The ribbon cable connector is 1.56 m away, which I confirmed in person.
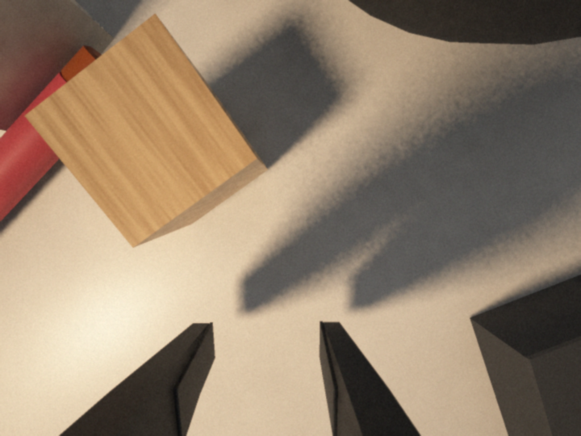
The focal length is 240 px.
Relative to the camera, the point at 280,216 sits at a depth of 0.11 m.
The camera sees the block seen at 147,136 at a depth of 0.06 m.
